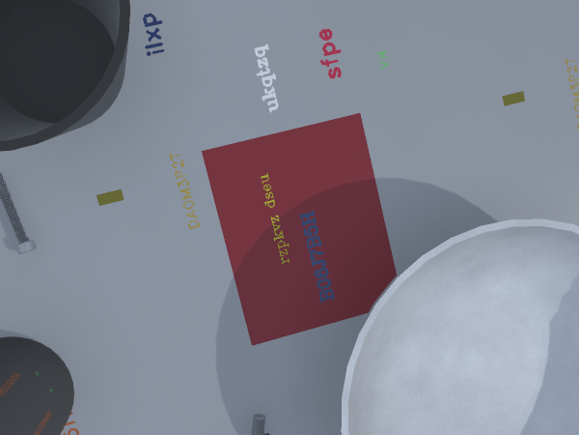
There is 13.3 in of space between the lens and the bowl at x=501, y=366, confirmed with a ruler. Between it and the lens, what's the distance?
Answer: 13.3 in, going by the figure you gave.
